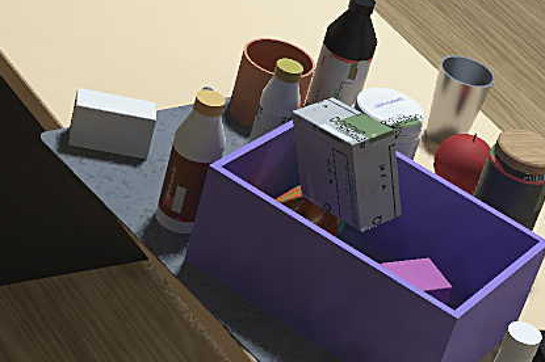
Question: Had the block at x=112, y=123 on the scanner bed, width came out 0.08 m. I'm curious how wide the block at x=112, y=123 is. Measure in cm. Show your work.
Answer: Actual size ≈ 8.0 cm (as stated)
There's nothing to calculate: the width is 8.0 cm.
